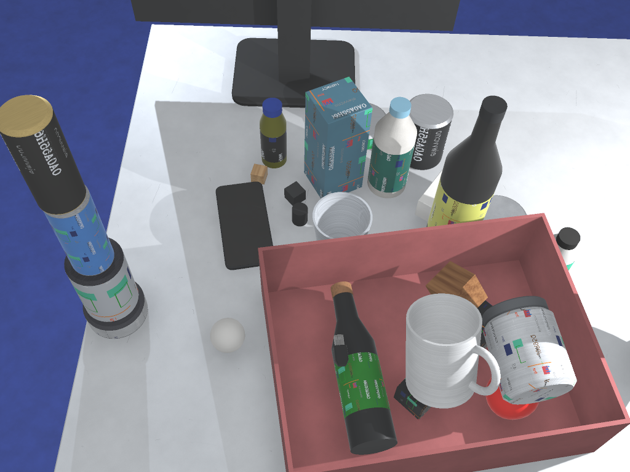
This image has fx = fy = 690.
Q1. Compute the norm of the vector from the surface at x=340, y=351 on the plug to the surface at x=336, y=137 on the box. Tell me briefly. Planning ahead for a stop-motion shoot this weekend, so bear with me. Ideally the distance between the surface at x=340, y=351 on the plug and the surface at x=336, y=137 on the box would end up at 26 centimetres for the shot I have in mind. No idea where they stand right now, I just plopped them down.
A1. It comes to 30.5 centimetres.

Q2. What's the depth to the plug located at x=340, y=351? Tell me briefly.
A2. About 89.2 centimetres.

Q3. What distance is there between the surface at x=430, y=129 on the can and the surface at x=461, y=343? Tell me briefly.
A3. About 39.8 centimetres apart.

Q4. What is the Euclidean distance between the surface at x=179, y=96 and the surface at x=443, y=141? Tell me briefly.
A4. About 47.5 centimetres.

